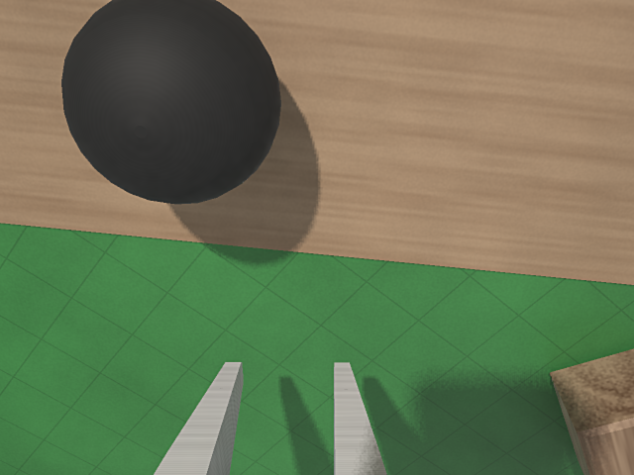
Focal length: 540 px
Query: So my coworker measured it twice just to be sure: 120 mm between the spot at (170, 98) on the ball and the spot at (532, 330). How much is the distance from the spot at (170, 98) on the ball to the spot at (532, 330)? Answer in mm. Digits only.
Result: 120
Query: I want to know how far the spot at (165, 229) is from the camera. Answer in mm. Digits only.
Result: 147
